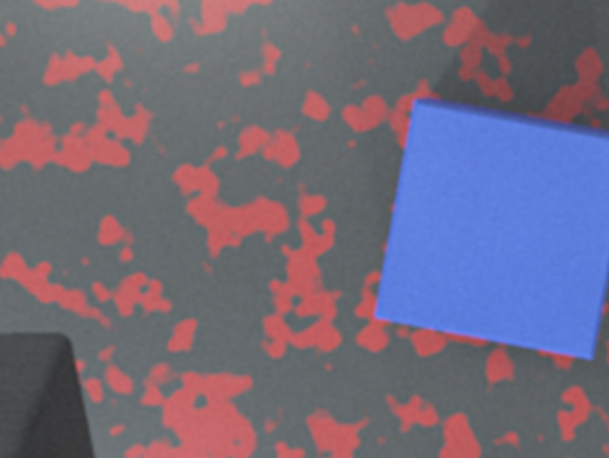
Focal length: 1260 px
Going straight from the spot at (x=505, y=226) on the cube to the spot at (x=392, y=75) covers 5 cm.
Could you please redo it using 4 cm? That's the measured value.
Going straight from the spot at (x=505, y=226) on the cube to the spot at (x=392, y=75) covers 4 cm.
